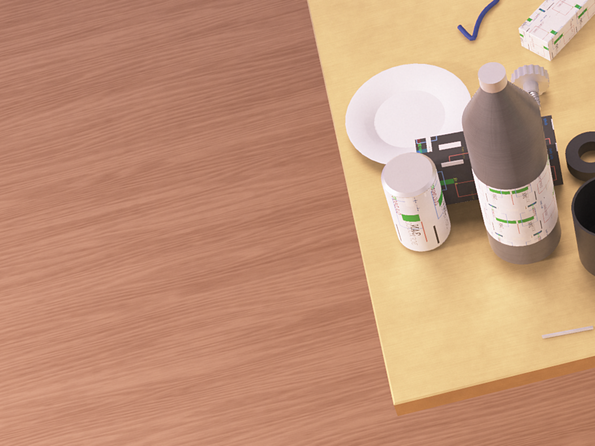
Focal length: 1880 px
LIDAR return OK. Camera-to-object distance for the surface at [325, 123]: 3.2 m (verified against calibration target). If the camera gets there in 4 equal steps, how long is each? That would be 0.8 m.
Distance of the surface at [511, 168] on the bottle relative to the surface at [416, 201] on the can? The straight-line distance between the surface at [416, 201] on the can and the surface at [511, 168] on the bottle is 0.14 m.
